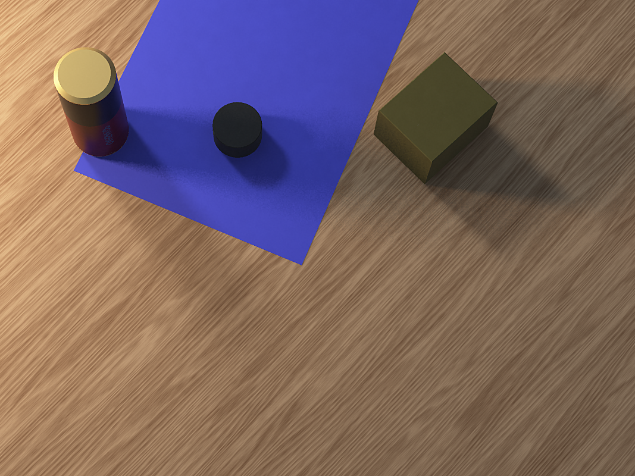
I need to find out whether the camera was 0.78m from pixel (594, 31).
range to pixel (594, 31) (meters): 1.37
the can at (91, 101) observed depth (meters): 1.18
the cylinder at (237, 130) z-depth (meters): 1.3
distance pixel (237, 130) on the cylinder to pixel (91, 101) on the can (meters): 0.16
